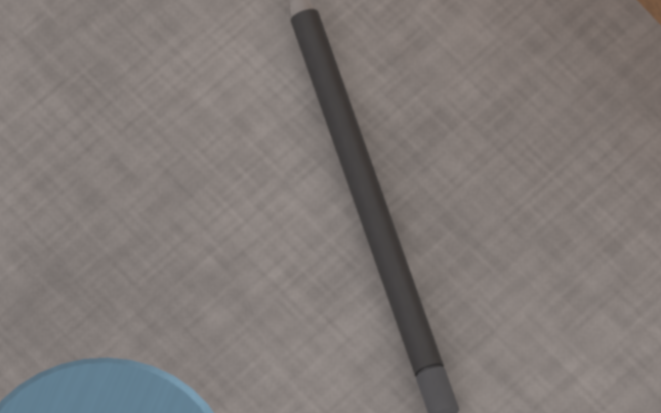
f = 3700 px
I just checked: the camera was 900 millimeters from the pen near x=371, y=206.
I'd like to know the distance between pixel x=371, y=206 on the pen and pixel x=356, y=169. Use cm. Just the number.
1.1
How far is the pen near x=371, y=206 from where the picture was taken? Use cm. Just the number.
90
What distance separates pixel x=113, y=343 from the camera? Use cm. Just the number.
89.6
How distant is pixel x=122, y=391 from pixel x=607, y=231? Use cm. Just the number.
17.4
